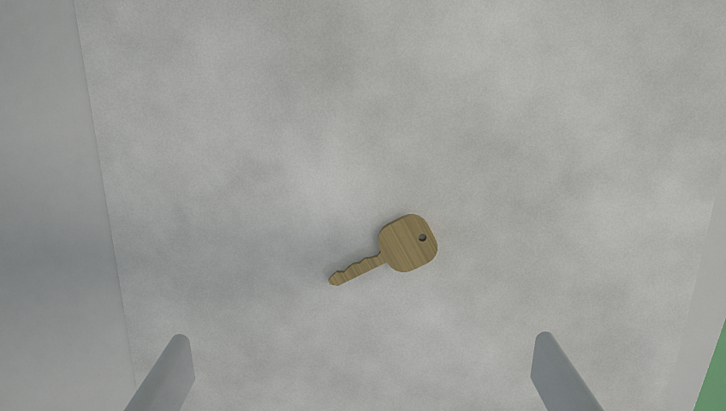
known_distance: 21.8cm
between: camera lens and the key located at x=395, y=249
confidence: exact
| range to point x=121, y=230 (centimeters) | 22.3 |
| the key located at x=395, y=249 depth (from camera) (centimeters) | 21.8 |
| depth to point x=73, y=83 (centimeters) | 20.5 |
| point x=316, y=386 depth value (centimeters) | 24.6 |
